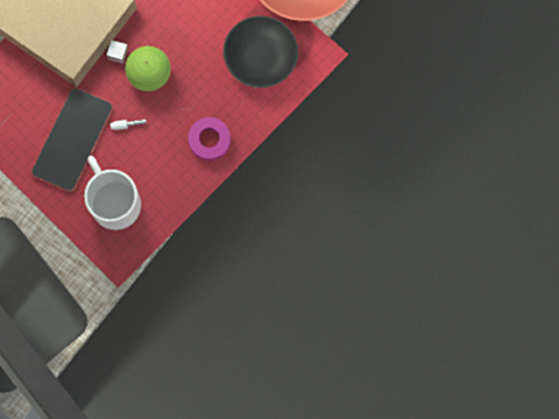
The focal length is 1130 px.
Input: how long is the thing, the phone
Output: Approx. 0.15 meters.
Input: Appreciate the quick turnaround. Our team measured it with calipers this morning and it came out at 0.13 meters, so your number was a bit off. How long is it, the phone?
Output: 0.13 meters.
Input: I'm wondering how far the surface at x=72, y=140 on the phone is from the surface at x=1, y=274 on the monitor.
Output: Approx. 0.19 meters.
